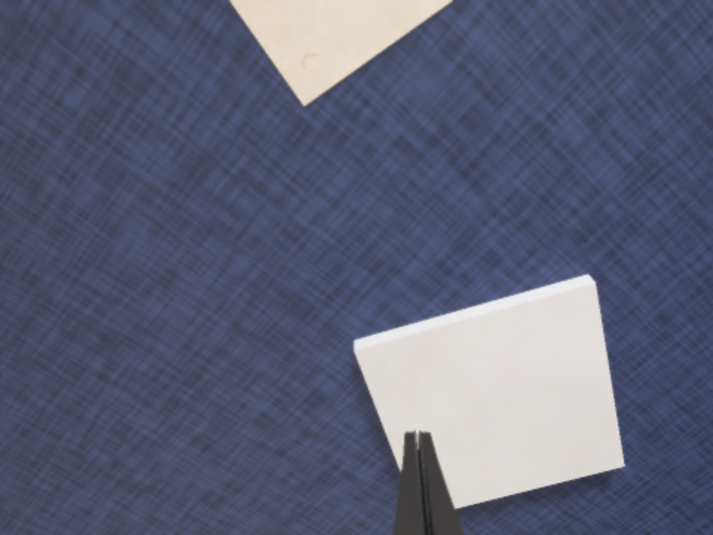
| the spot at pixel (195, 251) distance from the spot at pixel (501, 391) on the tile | 10.6 cm |
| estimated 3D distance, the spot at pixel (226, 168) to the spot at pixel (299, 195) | 2.1 cm |
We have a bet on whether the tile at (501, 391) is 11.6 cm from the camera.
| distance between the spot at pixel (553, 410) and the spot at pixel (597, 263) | 5.2 cm |
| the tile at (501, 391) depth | 18 cm |
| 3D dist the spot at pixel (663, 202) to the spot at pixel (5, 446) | 22.9 cm |
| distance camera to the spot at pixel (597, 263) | 16.8 cm |
